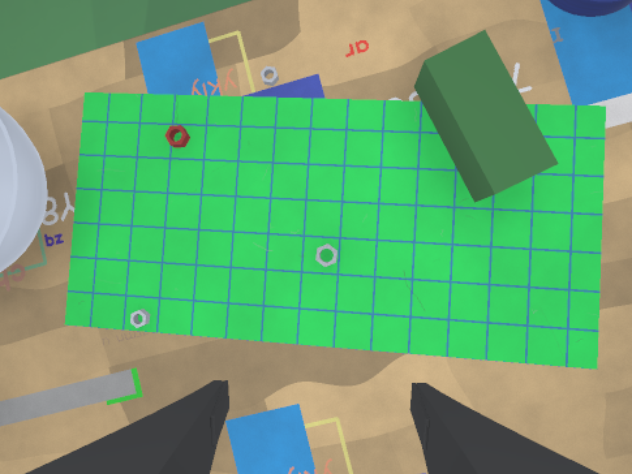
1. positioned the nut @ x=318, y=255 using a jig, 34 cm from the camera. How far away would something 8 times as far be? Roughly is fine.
272 cm
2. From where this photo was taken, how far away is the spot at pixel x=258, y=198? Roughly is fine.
36 cm
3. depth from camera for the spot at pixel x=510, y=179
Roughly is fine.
29 cm
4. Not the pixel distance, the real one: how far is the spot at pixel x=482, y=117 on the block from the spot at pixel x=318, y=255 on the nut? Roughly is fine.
17 cm
